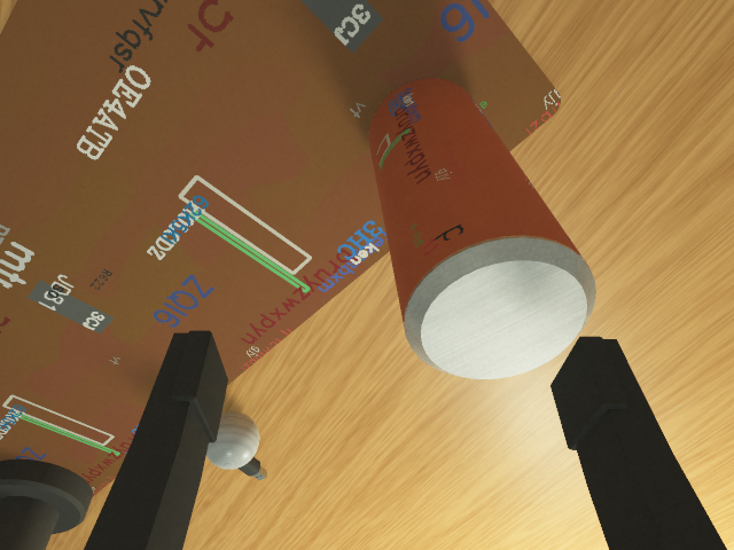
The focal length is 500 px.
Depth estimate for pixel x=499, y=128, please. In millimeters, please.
~246 mm
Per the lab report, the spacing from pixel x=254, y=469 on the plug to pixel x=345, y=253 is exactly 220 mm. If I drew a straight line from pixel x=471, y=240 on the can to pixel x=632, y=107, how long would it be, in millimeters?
~171 mm
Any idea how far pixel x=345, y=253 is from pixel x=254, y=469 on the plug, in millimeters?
220 mm
